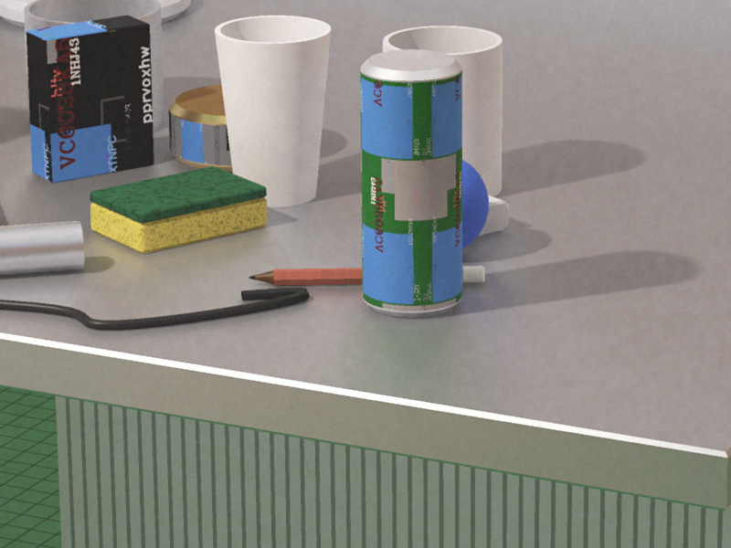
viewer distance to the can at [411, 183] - 169 centimeters
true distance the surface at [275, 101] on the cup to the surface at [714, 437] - 44 centimeters
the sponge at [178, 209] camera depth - 183 centimeters
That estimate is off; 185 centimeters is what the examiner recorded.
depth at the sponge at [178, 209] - 185 centimeters
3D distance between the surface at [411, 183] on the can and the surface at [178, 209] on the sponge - 19 centimeters
